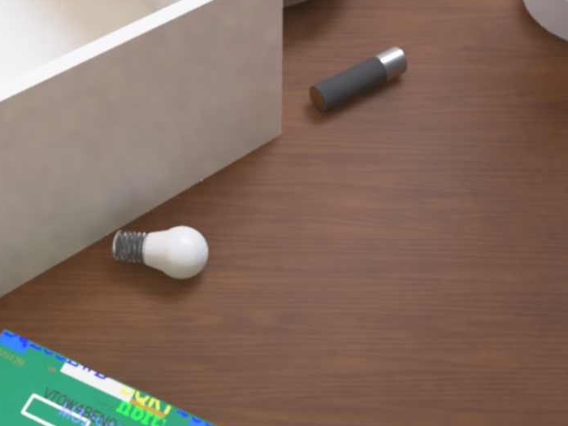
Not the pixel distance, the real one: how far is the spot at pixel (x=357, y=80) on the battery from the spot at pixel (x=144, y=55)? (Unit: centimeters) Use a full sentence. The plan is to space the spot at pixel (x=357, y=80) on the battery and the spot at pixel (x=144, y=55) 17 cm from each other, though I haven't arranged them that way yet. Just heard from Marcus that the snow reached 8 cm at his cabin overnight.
A string stretched from the spot at pixel (x=357, y=80) on the battery to the spot at pixel (x=144, y=55) would measure 16 cm.

